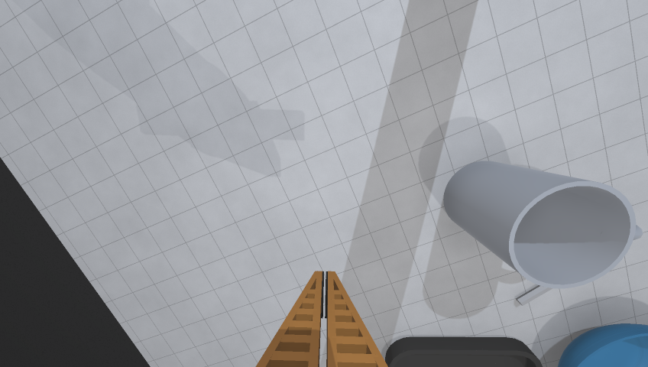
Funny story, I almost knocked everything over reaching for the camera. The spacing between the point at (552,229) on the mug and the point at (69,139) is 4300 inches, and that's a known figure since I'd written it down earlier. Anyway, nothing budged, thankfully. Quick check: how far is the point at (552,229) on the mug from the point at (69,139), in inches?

It looks closer to 18.4 inches, so I'd double-check that 4300 inches.

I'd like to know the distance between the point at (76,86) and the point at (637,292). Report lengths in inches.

24.6 inches

